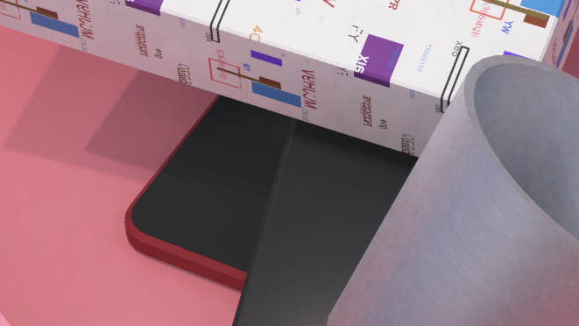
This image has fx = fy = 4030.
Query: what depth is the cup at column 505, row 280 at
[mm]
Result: 1004 mm.
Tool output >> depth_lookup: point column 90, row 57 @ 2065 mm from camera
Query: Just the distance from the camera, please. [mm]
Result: 2065 mm.
